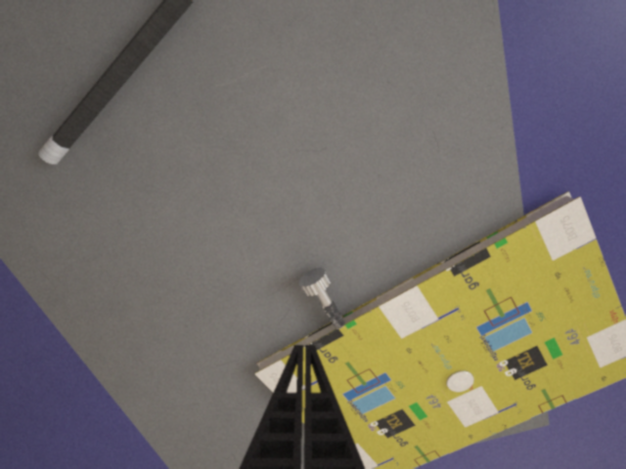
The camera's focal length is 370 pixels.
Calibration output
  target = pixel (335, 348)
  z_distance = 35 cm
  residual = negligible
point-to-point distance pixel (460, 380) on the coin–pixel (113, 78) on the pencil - 39.7 cm
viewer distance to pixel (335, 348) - 35 cm
